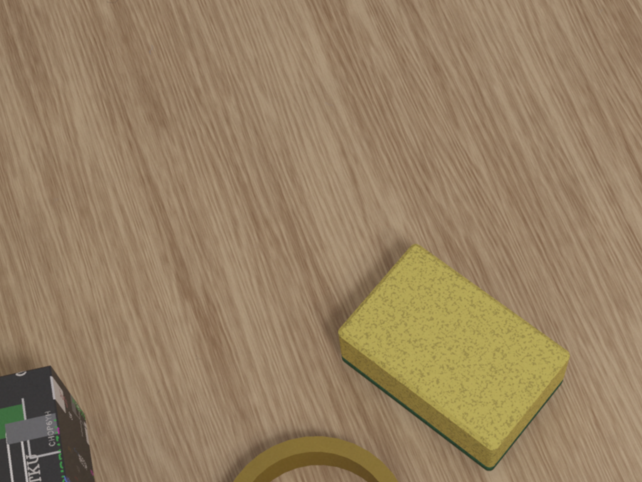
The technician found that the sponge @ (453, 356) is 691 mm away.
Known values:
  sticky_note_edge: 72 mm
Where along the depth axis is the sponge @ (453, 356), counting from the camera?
691 mm

